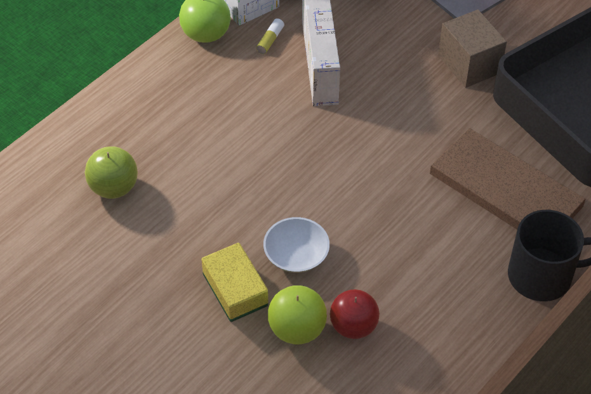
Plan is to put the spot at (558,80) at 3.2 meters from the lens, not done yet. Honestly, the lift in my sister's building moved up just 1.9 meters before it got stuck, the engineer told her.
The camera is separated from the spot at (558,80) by 1.93 meters.
